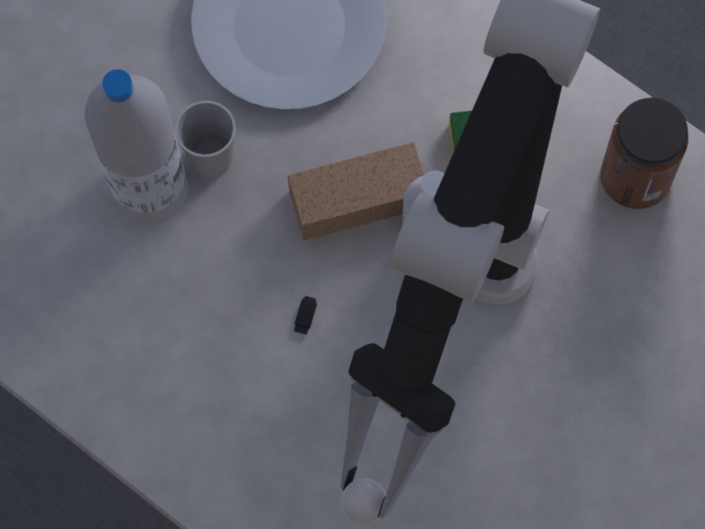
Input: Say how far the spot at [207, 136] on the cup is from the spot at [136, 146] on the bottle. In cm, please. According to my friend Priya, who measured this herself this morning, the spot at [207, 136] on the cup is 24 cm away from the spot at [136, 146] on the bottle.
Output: 24
